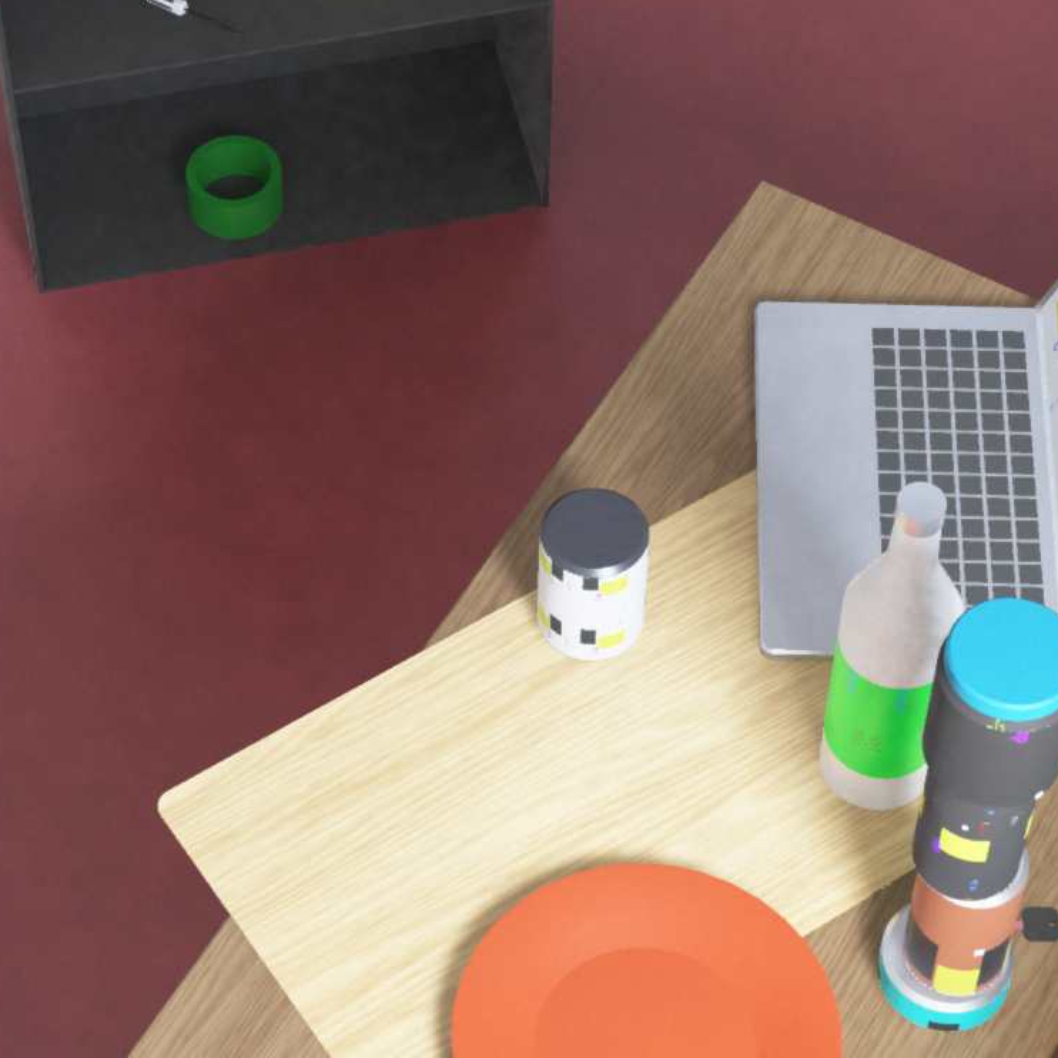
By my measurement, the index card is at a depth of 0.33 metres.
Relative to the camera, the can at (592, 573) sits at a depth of 2.34 metres.
